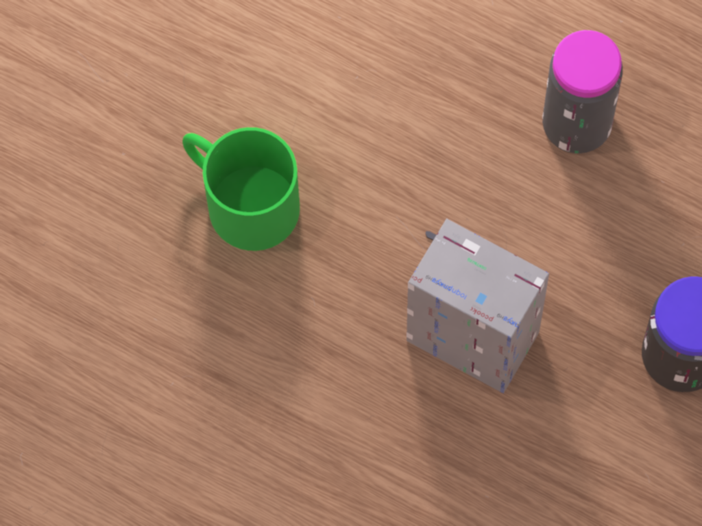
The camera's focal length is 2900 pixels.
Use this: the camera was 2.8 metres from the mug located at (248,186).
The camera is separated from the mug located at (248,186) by 2.8 metres.
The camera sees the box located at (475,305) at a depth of 2.58 metres.
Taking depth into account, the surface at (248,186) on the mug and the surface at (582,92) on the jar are 0.35 metres apart.
